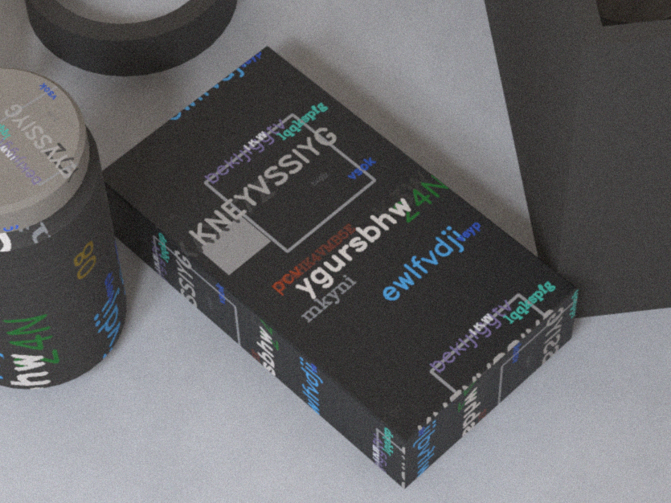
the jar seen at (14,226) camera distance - 736 mm
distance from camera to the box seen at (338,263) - 812 mm
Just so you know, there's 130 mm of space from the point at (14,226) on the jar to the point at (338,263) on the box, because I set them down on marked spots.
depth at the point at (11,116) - 709 mm
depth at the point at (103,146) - 845 mm
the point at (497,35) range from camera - 857 mm
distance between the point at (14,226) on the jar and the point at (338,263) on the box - 130 mm
